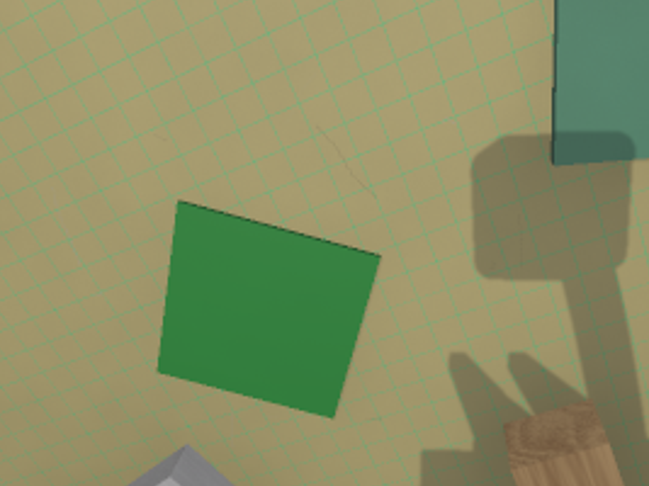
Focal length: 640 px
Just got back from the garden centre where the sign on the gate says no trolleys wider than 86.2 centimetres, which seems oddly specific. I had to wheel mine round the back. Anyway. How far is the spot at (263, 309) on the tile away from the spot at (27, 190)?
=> 8.8 centimetres
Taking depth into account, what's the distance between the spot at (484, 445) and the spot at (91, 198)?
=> 16.7 centimetres
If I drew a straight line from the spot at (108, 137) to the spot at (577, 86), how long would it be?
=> 14.3 centimetres
